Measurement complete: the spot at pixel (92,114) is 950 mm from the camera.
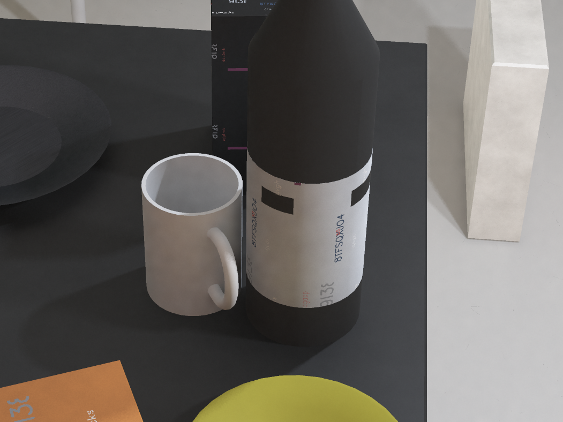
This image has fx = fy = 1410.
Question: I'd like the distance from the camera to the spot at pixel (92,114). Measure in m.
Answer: 0.95m

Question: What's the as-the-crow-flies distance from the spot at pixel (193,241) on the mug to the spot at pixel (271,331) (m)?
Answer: 0.07m

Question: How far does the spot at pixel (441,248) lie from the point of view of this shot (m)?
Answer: 1.86m

